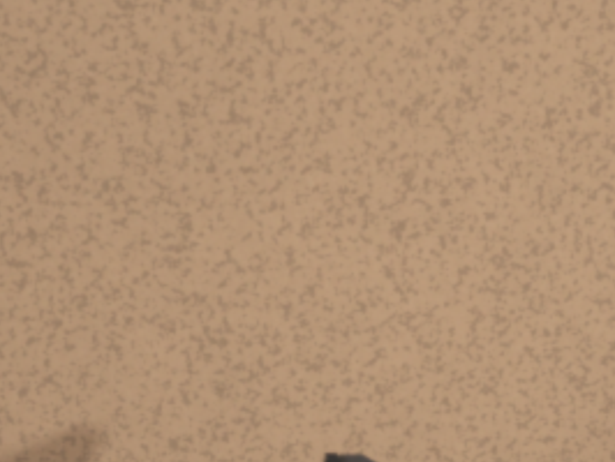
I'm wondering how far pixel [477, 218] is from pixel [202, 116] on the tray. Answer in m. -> Measured in 3D, the distance from pixel [202, 116] on the tray to pixel [477, 218] is 0.061 meters.
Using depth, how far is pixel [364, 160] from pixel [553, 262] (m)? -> The 3D distance between pixel [364, 160] and pixel [553, 262] comes to 0.047 meters.
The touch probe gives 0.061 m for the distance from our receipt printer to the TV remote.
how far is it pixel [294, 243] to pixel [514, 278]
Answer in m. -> Going straight from pixel [294, 243] to pixel [514, 278] covers 0.048 meters.
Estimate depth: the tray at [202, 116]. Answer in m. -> Measured from the camera, the tray at [202, 116] is 0.17 meters away.
